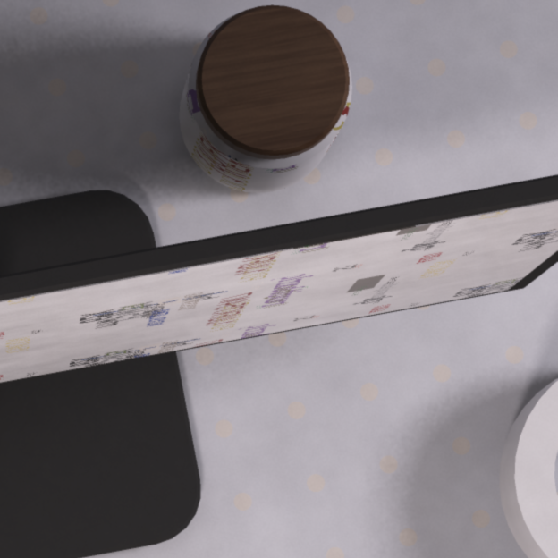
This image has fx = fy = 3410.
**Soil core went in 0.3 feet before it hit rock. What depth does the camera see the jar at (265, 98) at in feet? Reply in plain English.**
I'd say 5 feet.

